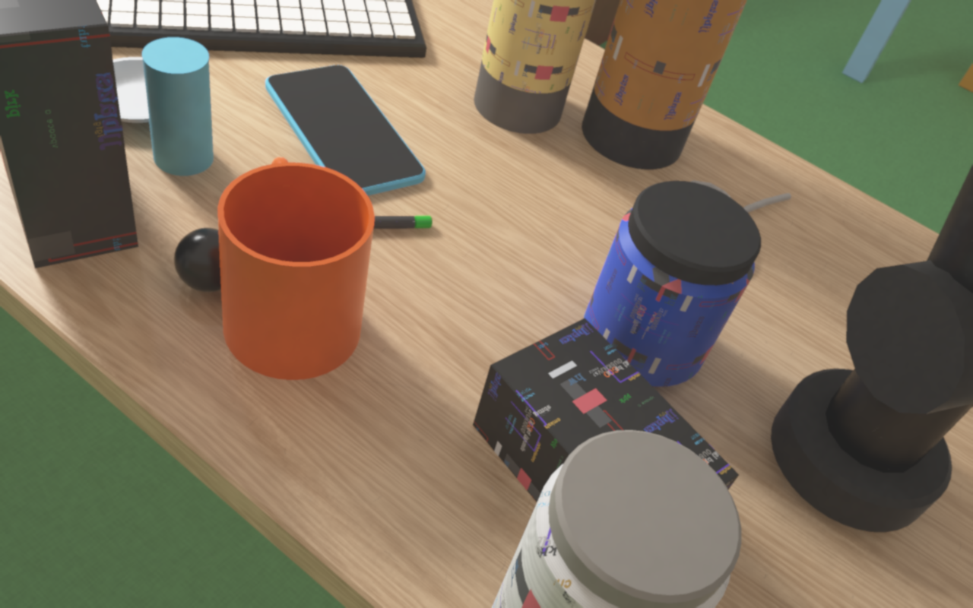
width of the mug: 7.9cm
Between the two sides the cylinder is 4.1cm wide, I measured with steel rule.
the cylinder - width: 4.1cm
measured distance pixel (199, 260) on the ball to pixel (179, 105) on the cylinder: 12.1cm
